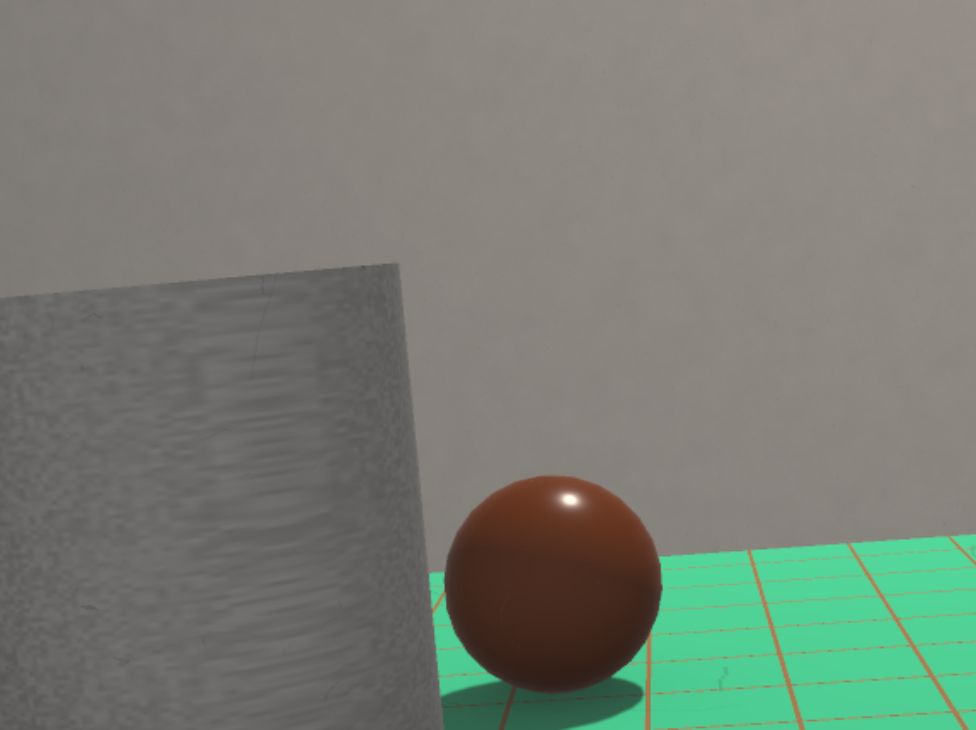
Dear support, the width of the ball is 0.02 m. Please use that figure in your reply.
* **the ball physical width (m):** 0.02
